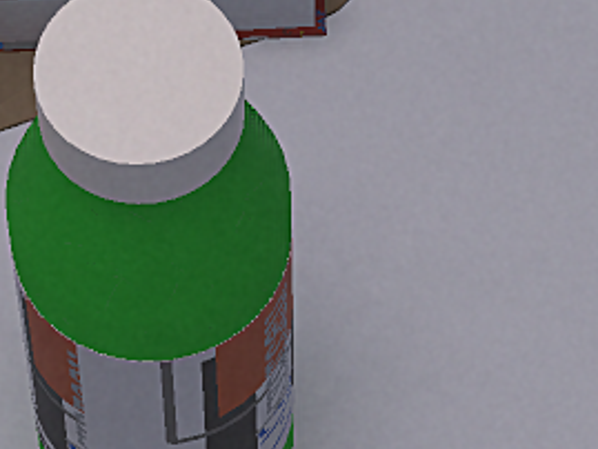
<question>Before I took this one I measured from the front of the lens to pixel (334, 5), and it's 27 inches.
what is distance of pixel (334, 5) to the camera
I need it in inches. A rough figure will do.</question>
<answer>27 inches</answer>
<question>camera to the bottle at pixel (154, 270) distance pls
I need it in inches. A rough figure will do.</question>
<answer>~22 inches</answer>
